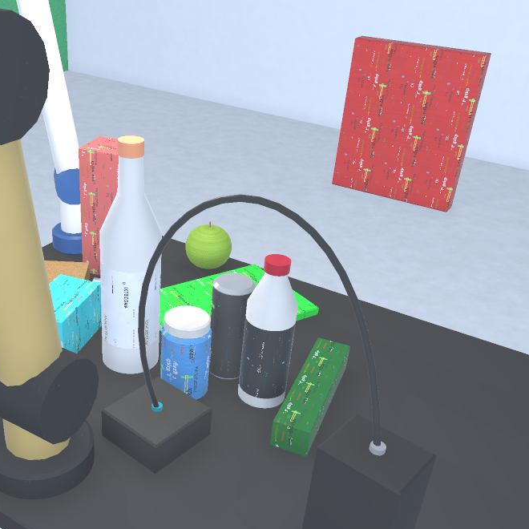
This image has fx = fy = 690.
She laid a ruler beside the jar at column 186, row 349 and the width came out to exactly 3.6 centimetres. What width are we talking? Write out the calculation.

Real span = 3.6 cm (from the question)
No estimate is needed, so the answer is 3.6 cm.
